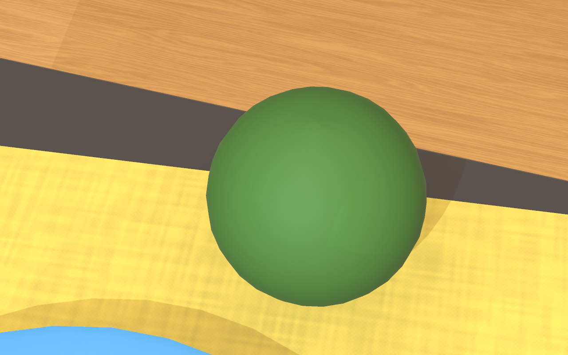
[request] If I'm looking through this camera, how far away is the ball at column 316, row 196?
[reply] Looks like 0.288 m.
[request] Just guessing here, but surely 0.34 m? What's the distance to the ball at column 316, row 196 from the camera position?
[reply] The ball at column 316, row 196 sits about 0.288 m away.
